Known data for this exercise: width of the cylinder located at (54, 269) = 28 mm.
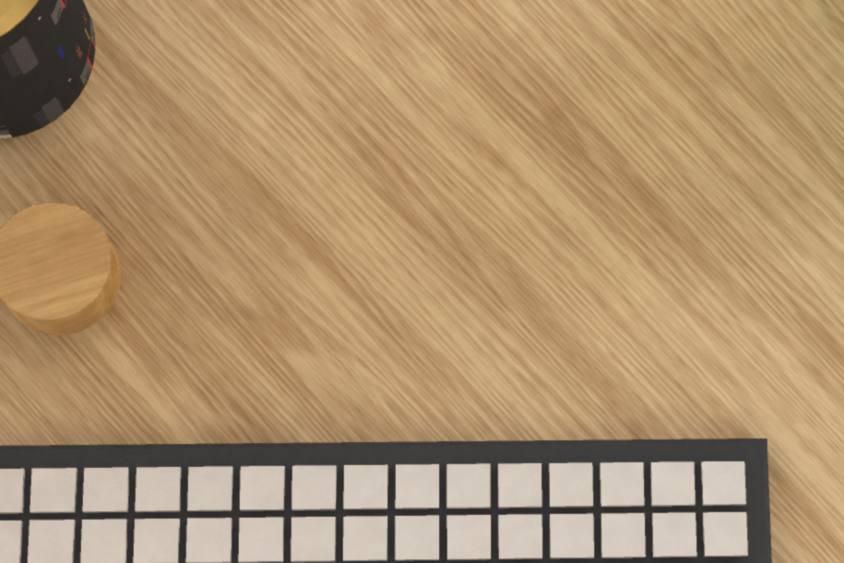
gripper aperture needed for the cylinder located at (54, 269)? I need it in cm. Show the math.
True size ≈ 2.8 cm (your figure)
Answer: 2.8 cm
